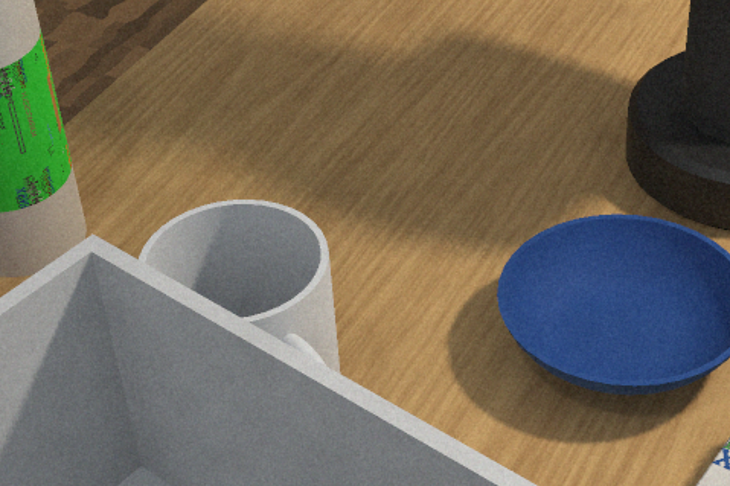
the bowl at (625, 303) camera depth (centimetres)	67.3
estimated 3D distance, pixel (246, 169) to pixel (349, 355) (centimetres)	15.2
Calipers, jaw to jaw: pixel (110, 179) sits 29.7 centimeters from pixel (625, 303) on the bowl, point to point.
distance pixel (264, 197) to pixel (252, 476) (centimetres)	24.7
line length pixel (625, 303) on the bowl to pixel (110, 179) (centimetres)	29.7
